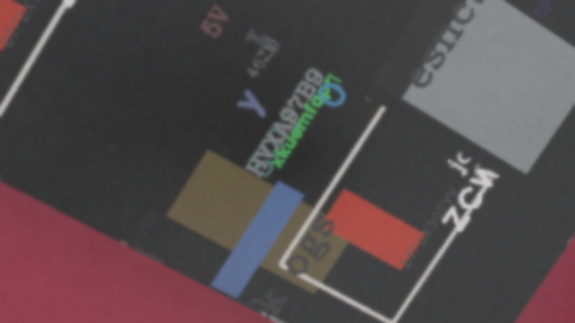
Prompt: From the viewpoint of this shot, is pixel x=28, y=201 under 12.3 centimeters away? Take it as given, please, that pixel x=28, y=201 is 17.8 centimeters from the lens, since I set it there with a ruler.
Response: no

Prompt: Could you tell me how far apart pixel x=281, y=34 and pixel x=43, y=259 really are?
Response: approximately 5.8 centimeters

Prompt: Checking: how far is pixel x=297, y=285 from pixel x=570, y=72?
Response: approximately 5.8 centimeters

